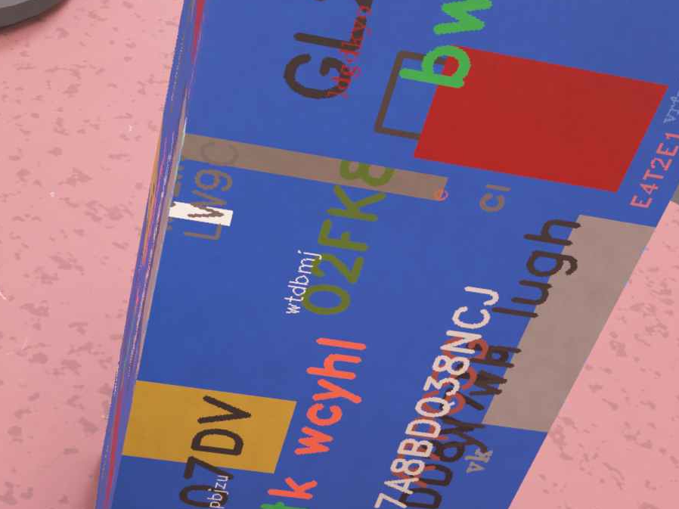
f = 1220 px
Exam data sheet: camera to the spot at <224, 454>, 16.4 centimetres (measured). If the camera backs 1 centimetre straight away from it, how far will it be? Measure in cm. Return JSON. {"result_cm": 17.4}
